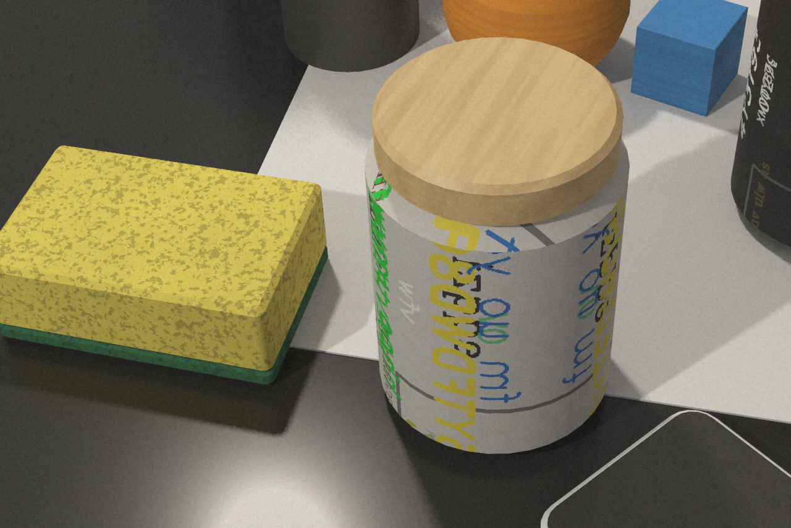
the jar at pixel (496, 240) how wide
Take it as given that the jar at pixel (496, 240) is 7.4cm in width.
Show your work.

Actual size = 7.4 cm (from the question)
So the width is 7.4 cm.
